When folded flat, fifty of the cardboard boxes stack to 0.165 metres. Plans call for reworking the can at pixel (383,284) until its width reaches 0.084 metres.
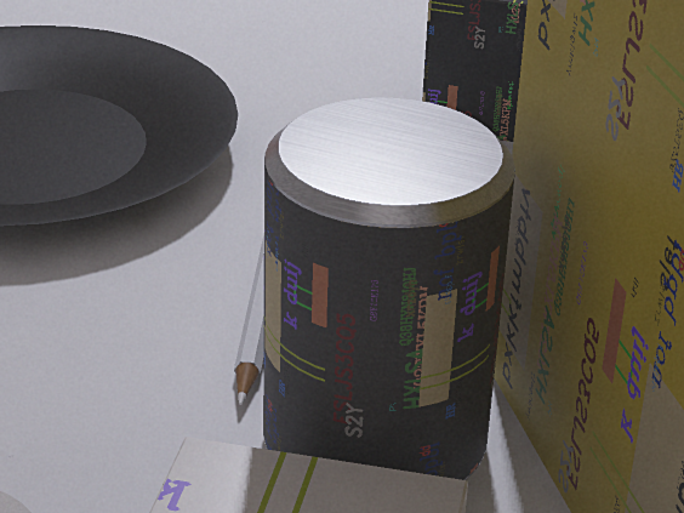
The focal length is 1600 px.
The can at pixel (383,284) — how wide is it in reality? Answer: 0.071 metres
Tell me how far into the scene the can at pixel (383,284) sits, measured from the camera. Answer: 0.453 metres
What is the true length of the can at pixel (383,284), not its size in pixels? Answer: 0.113 metres
